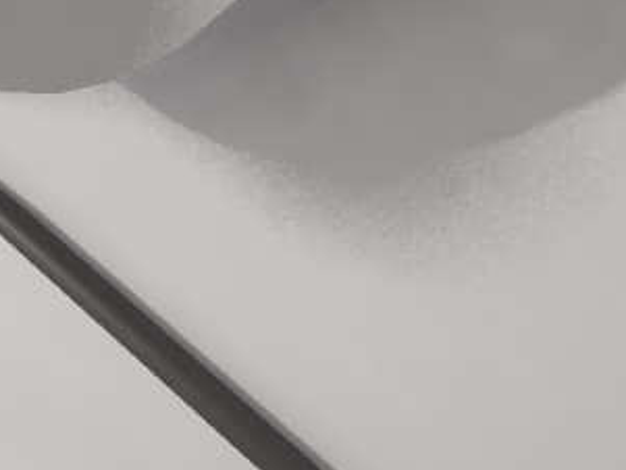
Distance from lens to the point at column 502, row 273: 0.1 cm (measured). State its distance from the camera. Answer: About 0.101 meters, going by the photo. Is 0.1 cm a typo?
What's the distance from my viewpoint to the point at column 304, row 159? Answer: 0.109 meters
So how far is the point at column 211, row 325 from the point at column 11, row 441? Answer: 0.07 meters
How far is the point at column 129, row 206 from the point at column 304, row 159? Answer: 0.034 meters
